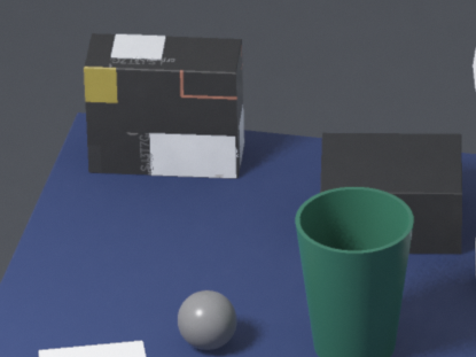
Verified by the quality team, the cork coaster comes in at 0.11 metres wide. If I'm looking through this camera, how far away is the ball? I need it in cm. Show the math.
Actual size ≈ 4.2 cm
Edges: (178, 320), (236, 320)
Size in pixels = 236 − 178 = 58 px
Focal length ≈ 4140 px
Depth = focal length × actual size / size in pixels = 4140 × 4.2 / 58 = 299.8 cm
